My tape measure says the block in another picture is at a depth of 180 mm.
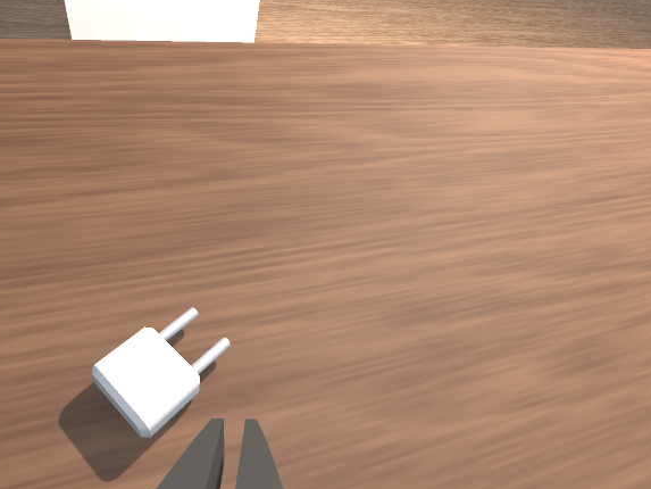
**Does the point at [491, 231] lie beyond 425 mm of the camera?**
no

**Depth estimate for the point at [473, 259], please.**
246 mm

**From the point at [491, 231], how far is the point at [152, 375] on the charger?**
208 mm

